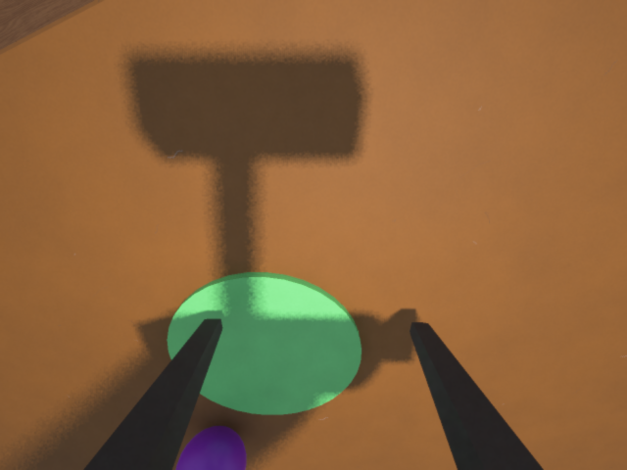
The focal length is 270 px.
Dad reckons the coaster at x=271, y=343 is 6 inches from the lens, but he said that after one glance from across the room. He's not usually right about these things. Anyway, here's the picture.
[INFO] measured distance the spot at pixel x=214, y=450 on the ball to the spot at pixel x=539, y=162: 8 inches.
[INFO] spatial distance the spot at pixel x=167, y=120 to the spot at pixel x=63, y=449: 10 inches.
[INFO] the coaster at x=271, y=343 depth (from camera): 5 inches.
